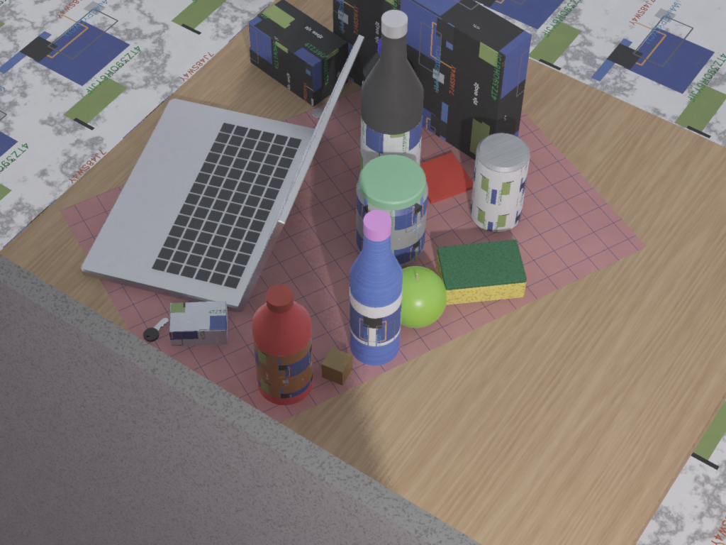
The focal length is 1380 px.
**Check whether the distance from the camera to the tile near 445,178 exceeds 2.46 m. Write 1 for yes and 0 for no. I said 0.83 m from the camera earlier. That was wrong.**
0

